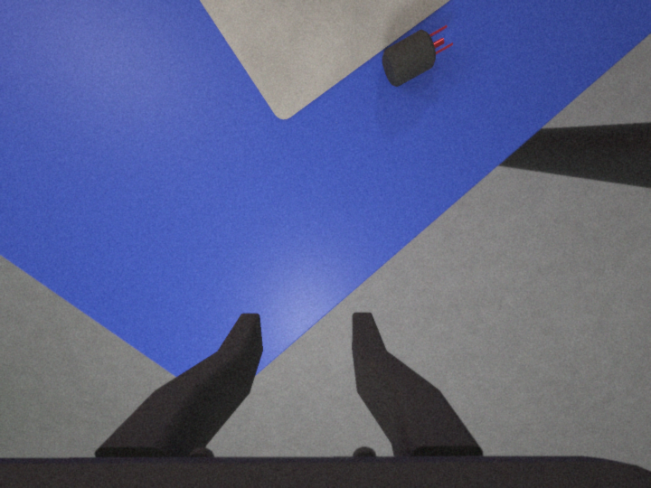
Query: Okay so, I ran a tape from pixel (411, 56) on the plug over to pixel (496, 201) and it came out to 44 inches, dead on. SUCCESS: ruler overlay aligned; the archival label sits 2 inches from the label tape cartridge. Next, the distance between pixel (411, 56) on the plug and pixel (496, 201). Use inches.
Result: 44 inches
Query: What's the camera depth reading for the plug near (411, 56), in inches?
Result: 8.8 inches
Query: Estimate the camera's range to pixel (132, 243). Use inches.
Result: 12.1 inches
